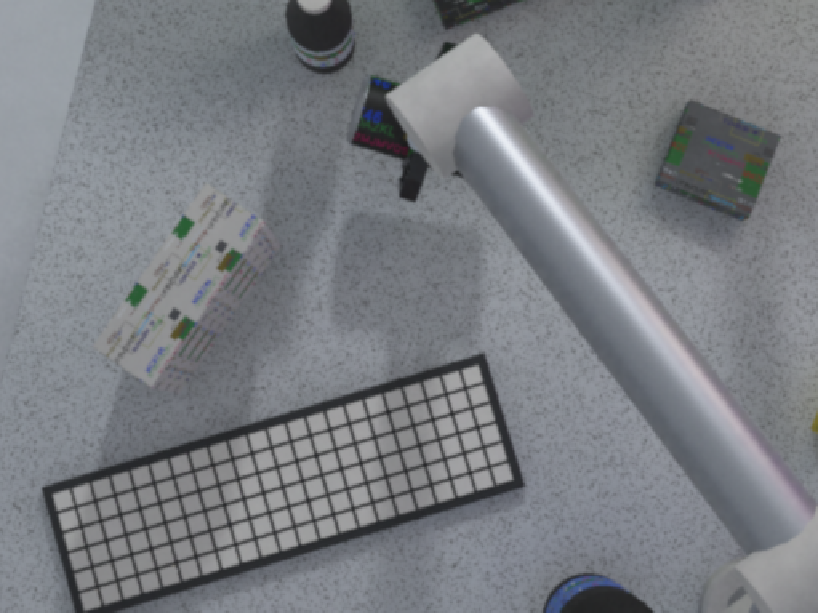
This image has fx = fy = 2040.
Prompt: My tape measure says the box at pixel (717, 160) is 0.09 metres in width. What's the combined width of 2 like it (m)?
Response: 0.18 metres.

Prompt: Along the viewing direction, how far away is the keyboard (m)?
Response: 1.87 metres.

